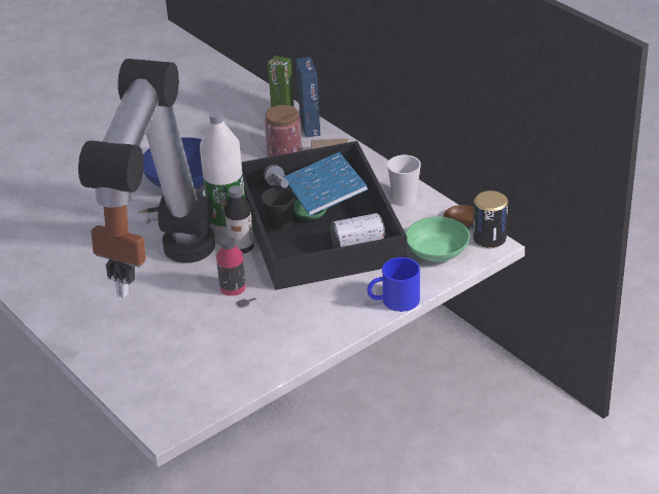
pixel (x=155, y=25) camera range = 13.2 feet.
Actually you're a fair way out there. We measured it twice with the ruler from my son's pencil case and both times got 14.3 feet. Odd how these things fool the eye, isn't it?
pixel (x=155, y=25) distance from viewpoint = 14.3 feet.
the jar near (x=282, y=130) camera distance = 12 feet.
